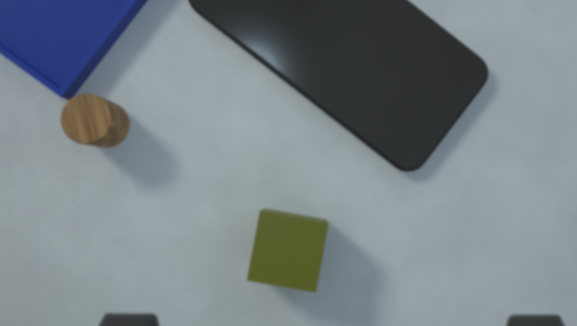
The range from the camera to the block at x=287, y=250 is 0.27 metres.
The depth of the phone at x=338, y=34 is 0.296 metres.
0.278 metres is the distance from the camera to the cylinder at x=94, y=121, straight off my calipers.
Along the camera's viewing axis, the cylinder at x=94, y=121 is 0.278 metres out.
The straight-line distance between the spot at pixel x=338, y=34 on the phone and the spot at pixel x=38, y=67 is 0.149 metres.
